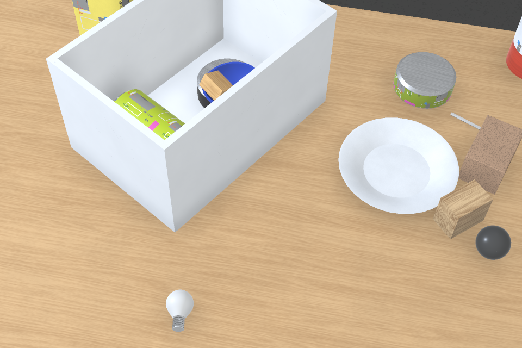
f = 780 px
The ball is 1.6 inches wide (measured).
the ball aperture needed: 1.6 inches.
